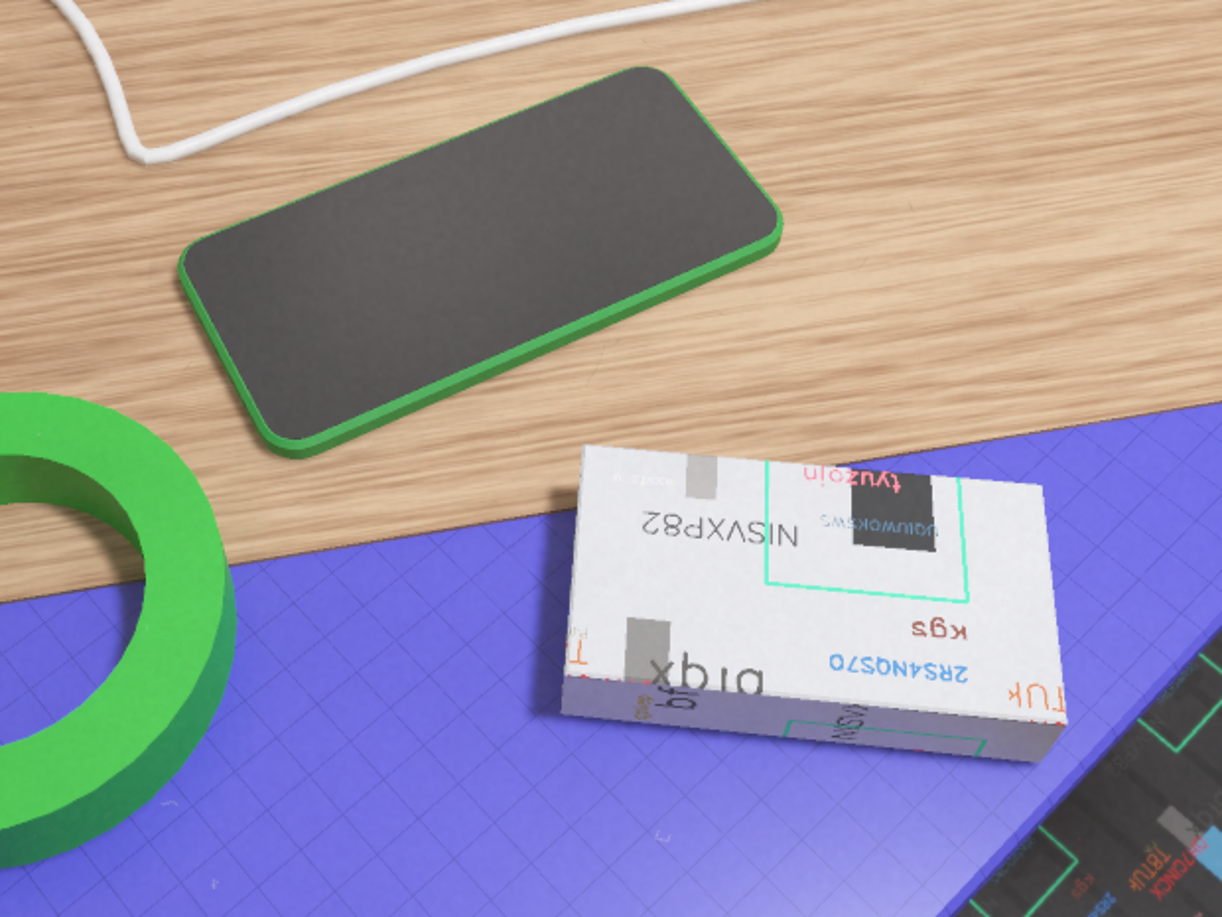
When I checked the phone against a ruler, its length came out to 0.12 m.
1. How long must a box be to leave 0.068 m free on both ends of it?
That would be 0.256 m.
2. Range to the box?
0.291 m.
